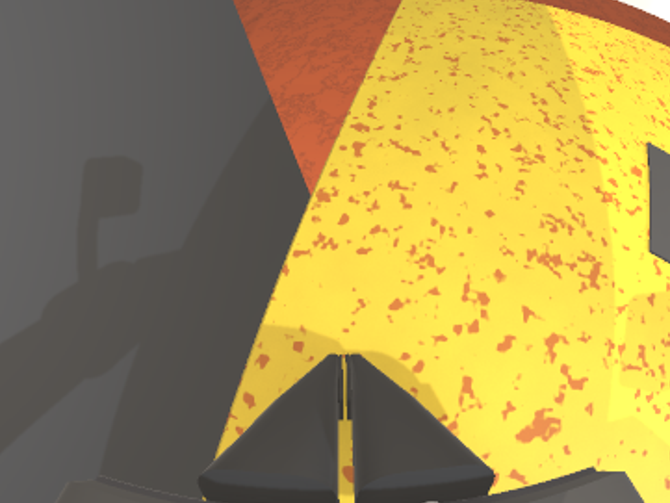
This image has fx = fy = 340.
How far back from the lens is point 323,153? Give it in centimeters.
150.9 cm
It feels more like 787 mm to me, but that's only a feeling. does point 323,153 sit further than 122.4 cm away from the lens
yes
